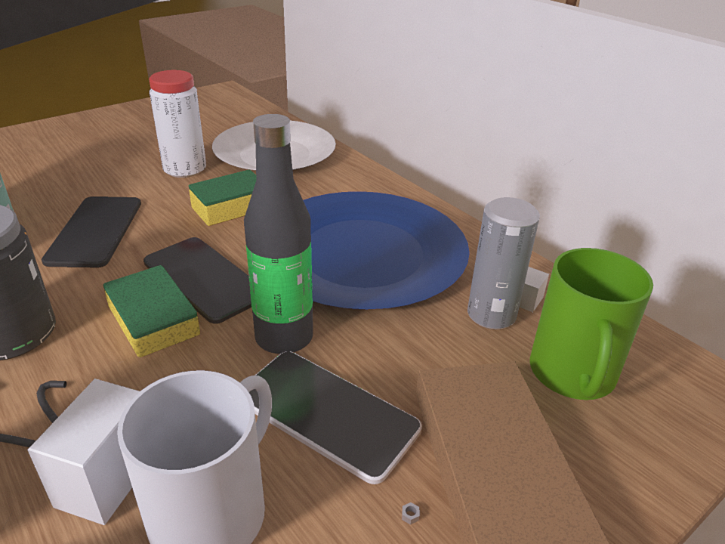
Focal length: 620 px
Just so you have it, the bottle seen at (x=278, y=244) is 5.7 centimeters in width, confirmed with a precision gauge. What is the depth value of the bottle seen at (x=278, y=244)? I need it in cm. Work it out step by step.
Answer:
Actual span ~ 5.7 cm, as given
Endpoints: (245, 236), (310, 231)
Span in the image = sqrt((310 - 245)**2 + (236 - 231)**2) = 65 px
Distance = focal length * actual span / span in the image = 620 * 5.7 / 65 = 54.4 cm
